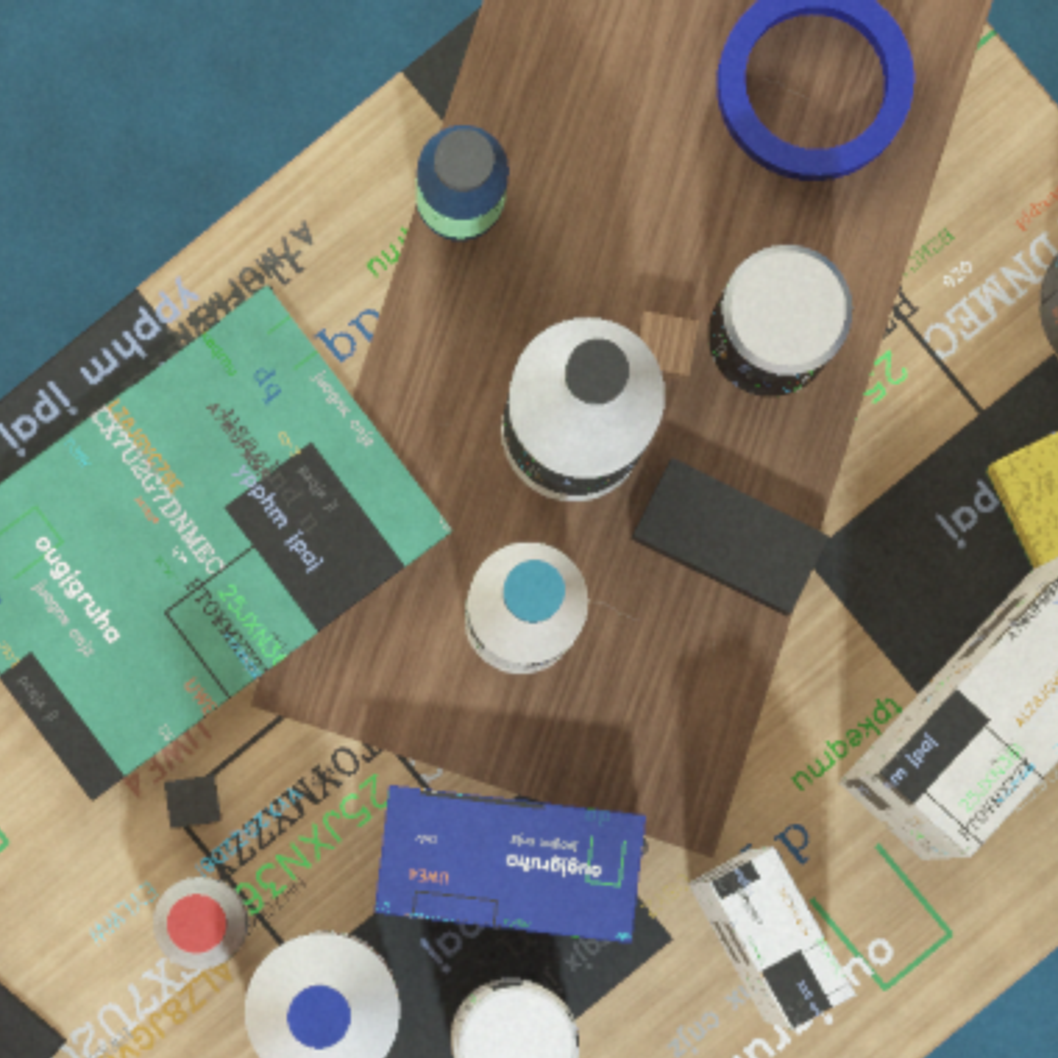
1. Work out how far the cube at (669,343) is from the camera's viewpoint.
About 8.5 ft
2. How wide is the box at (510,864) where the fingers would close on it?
About 0.2 ft
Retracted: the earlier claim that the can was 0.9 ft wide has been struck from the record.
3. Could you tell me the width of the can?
About 0.2 ft
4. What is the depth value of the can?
About 8.2 ft
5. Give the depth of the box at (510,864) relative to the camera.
About 8.3 ft
